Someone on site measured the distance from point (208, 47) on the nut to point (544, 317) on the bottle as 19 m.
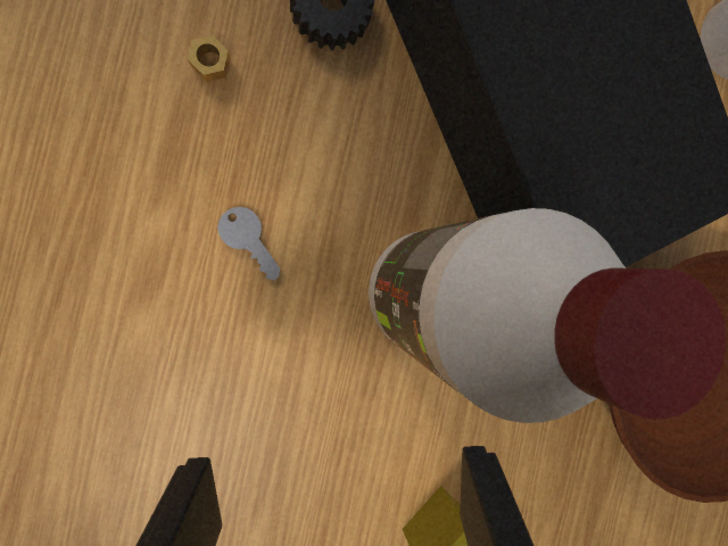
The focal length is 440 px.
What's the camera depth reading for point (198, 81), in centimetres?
Around 20.9 centimeters
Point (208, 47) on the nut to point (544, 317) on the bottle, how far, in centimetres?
That 19 m doesn't fit this picture. I'd estimate 19.1 centimeters.
